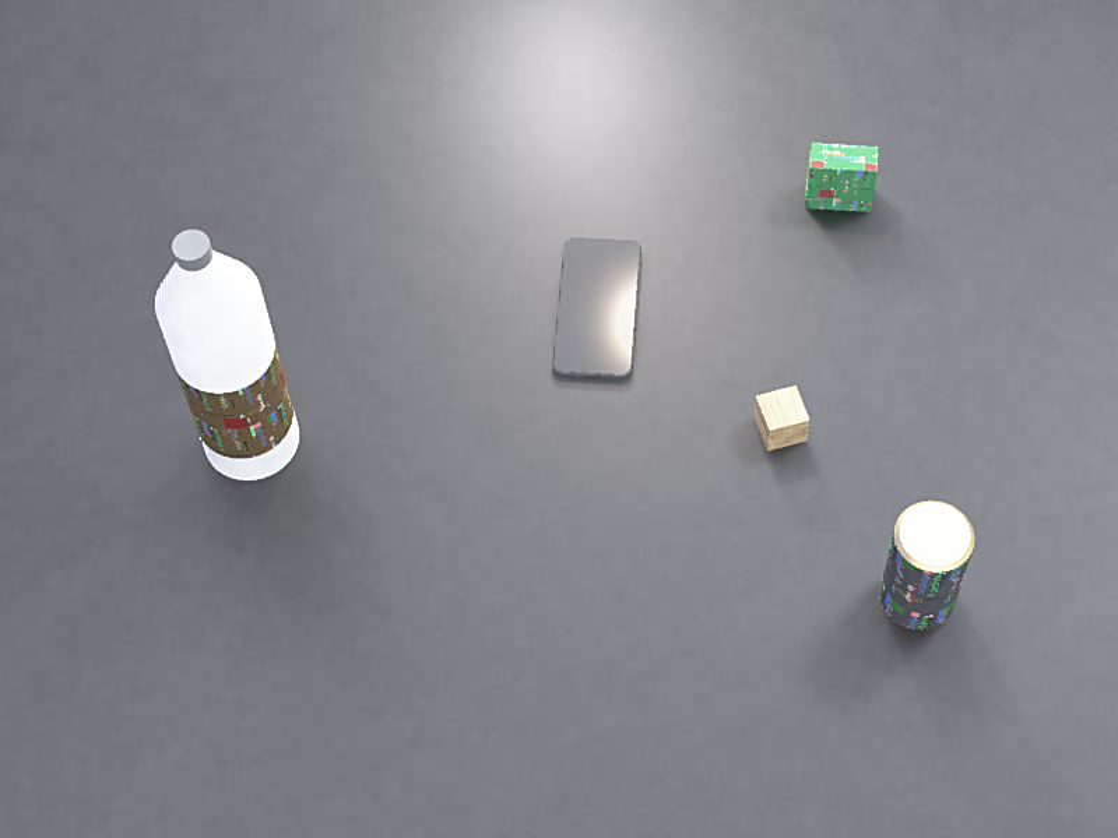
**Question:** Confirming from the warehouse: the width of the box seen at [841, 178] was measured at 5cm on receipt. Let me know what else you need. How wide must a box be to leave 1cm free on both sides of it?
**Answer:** 7cm.

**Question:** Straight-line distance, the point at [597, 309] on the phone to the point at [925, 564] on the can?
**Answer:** Roughly 34cm.

